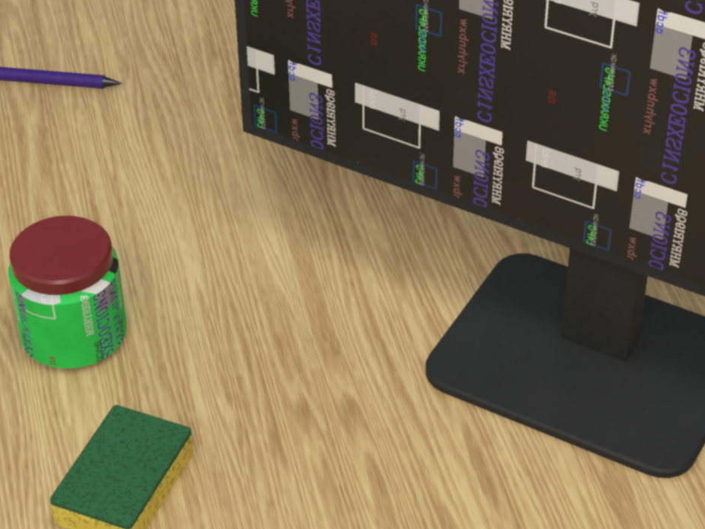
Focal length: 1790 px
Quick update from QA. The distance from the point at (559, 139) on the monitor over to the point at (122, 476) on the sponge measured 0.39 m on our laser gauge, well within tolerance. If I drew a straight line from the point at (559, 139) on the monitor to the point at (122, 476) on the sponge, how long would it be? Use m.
0.39 m.
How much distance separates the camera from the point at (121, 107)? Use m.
1.62 m.
